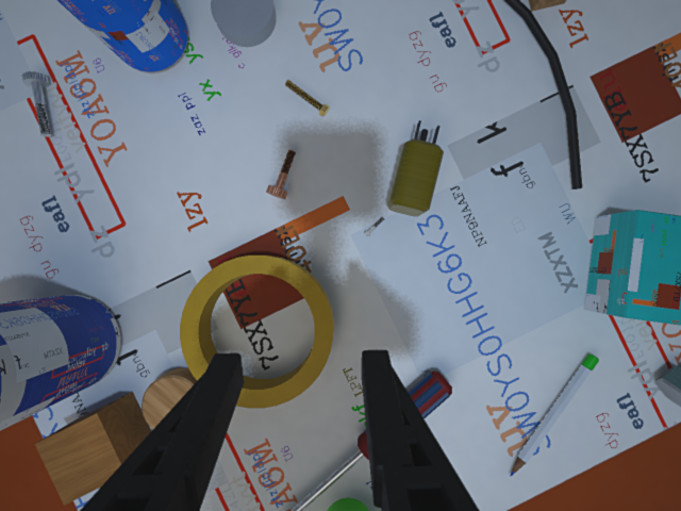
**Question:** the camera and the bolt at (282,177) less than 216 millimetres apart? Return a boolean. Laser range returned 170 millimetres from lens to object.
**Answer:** true

